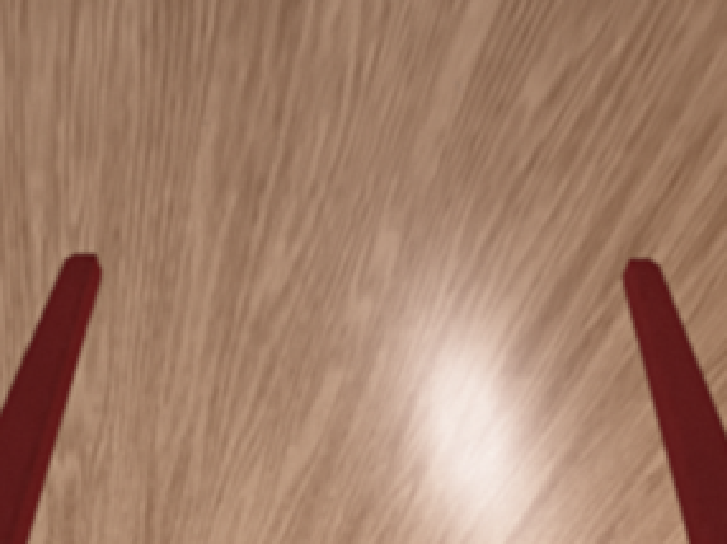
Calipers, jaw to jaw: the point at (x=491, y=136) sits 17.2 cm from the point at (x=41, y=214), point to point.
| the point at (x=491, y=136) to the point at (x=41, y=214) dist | 17.2 cm |
